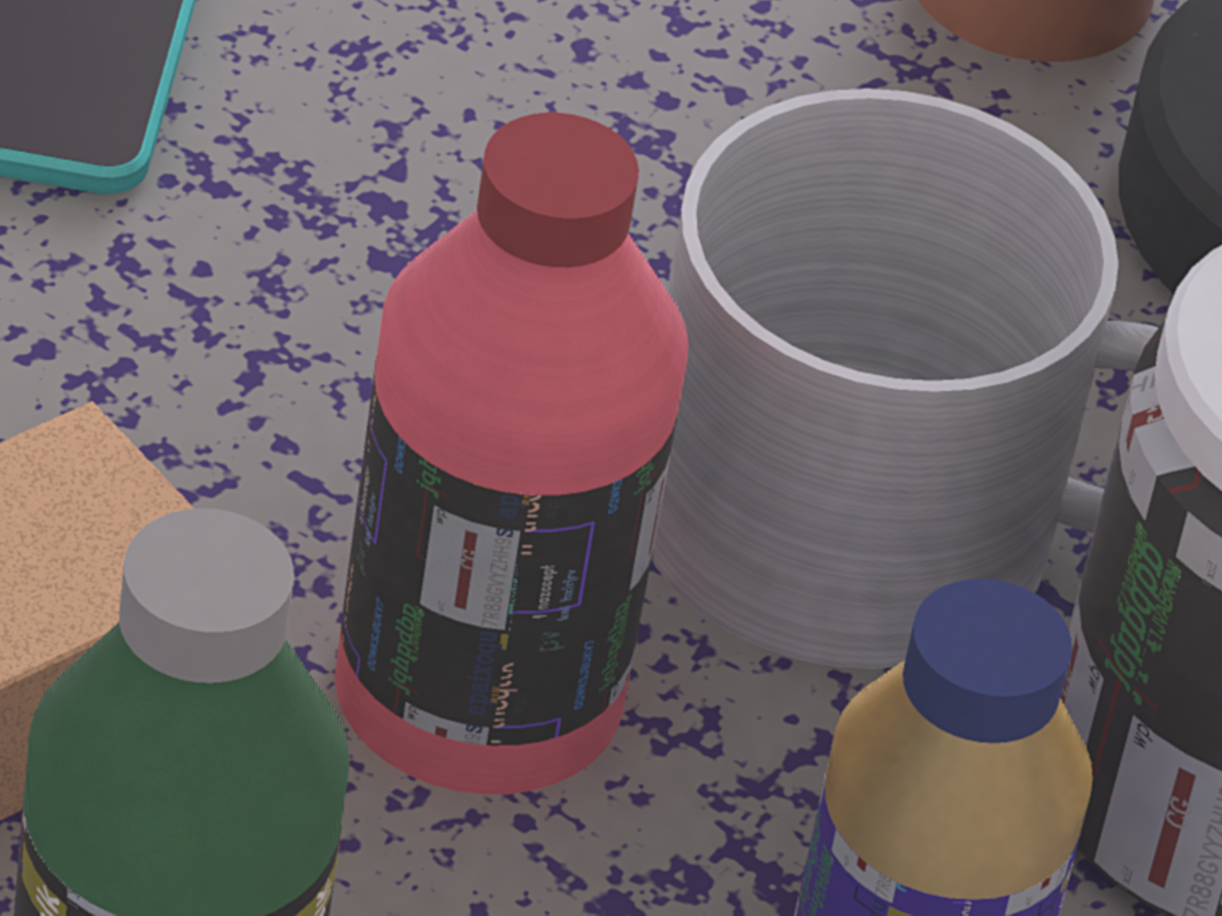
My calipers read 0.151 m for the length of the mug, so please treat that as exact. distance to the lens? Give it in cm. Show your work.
True size: about 15.1 cm (as stated)
Endpoints: (849, 667), (948, 101)
Apparent size = sqrt((948 - 849)^2 + (667 - 101)^2) = 575 px
Focal length: about 6060 px
Distance = focal length * true size / apparent size = 6060 * 15.1 / 575 = 159.1 cm
